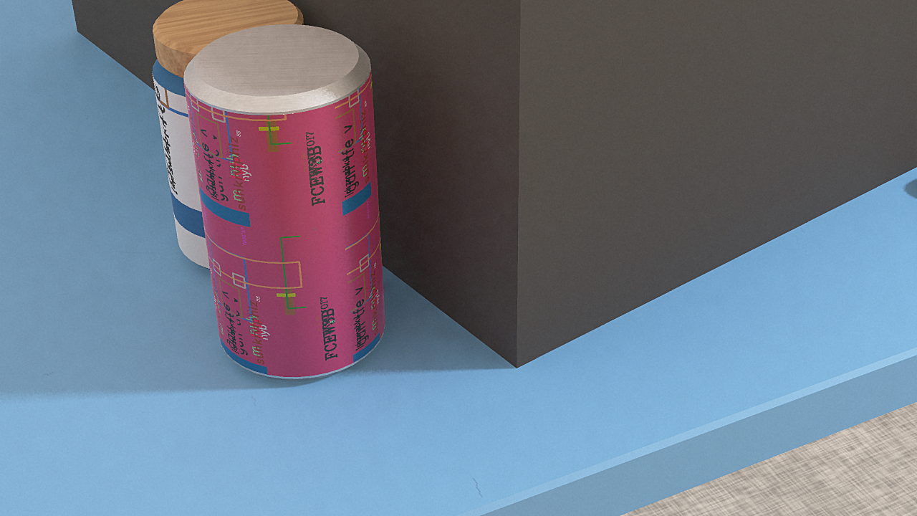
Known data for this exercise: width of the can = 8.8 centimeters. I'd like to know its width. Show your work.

True size ≈ 8.8 cm, as given
No estimate is needed, so the answer is 8.8 cm.
